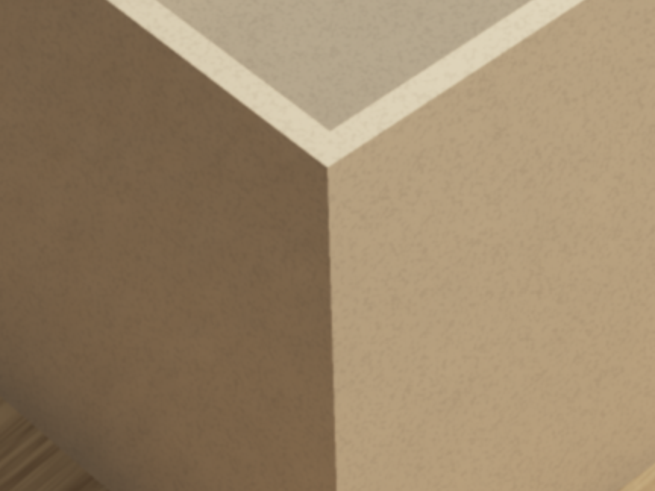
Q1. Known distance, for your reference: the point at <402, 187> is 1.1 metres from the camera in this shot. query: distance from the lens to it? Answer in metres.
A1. 1.1 metres

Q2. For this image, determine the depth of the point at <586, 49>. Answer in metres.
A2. 1.127 metres

